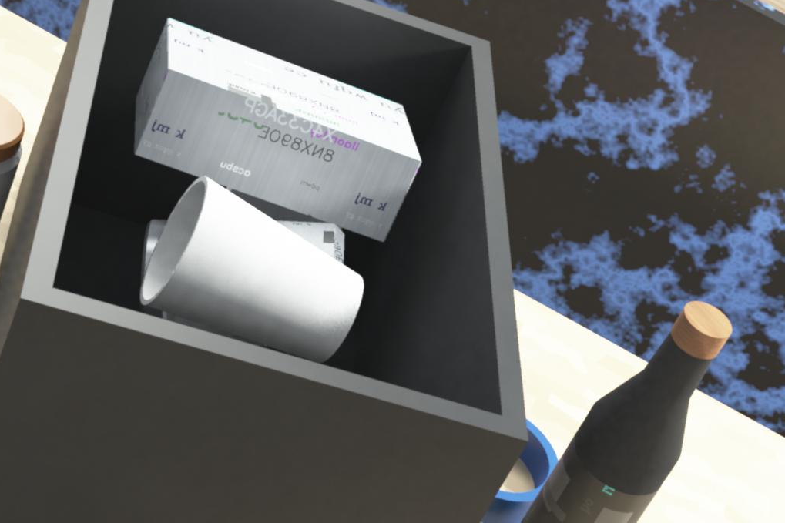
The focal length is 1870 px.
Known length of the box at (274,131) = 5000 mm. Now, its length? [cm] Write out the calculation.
5000 mm can't be right, so I'll go by the picture.
Distance from the camera ≈ 111.9 cm
Opposite edges: (141, 82), (411, 183)
Size in the image = √((411 - 141)² + (183 - 82)²) = 288 px
Actual size = distance from the camera · size in the image / focal length = 111.9 · 288 / 1870 = 17.2 cm
